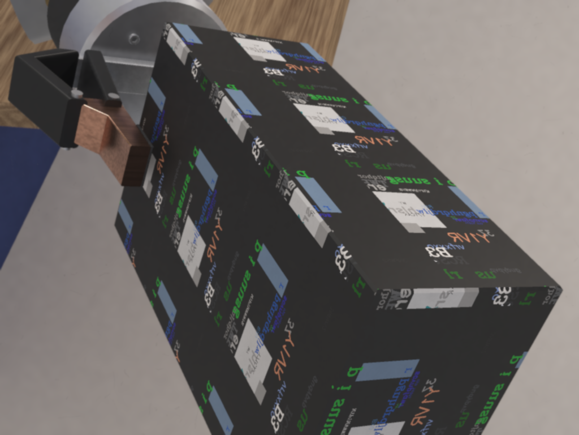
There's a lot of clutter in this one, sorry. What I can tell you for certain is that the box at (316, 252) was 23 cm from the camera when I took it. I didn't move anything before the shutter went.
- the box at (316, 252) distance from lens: 23 cm
